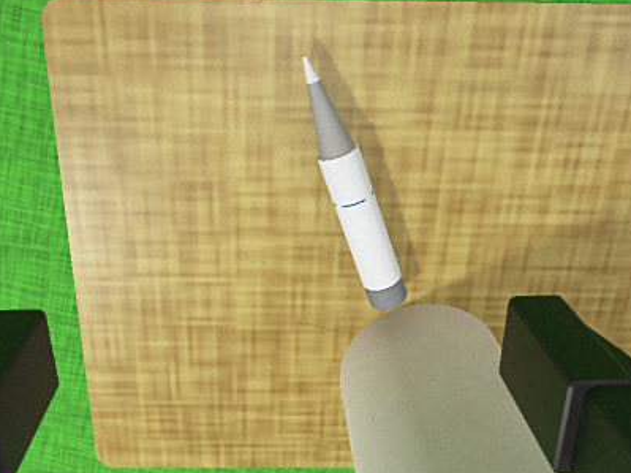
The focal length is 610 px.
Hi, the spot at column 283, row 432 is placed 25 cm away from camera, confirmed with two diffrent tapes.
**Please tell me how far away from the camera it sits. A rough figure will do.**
25 cm

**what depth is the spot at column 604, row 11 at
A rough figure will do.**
roughly 19 cm

